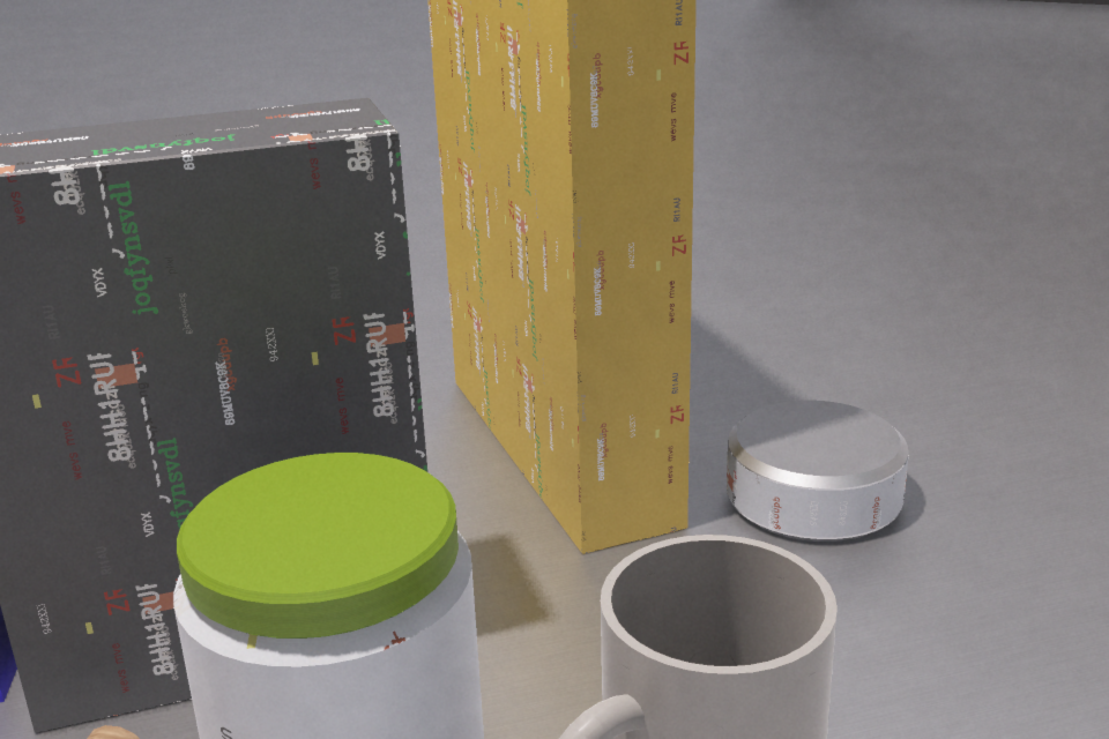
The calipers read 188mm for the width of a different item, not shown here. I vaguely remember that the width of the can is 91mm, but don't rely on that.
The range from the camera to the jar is 336mm.
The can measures 82mm across.
